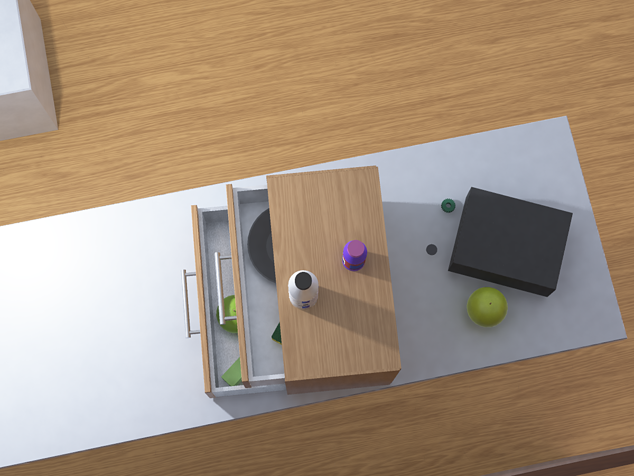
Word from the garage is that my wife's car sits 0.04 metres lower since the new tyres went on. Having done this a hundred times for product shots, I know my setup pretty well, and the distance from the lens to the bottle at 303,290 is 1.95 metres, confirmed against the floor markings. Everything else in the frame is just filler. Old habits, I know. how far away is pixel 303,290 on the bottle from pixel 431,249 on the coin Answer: 0.5 metres
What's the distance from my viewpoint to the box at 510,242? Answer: 2.29 metres
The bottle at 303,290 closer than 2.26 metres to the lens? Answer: Yes
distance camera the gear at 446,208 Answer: 2.38 metres
